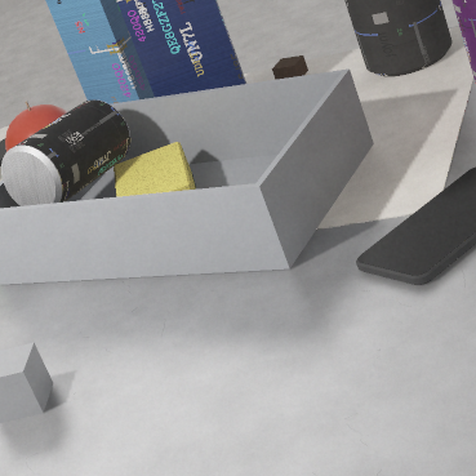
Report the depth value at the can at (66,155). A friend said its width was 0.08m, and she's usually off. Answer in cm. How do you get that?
Physical span ≈ 6.5 cm
Endpoints: (46, 125), (85, 186)
Span in the image = √((85 - 46)² + (186 - 125)²) = 72 px
Focal length ≈ 1310 px
Distance = focal length × physical span / span in the image = 1310 × 6.5 / 72 = 118.3 cm
